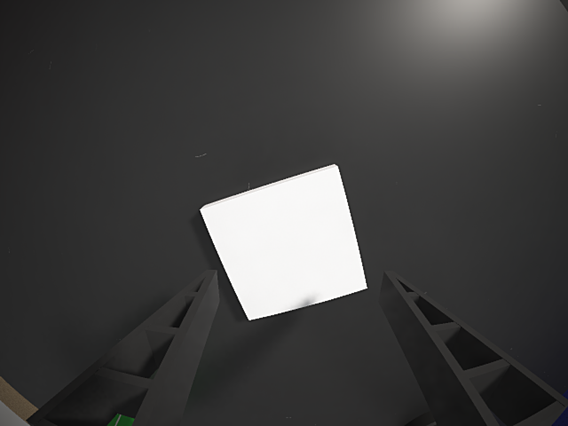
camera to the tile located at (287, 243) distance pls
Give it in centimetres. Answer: 15.7
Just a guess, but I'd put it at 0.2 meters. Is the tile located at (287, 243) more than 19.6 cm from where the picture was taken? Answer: No
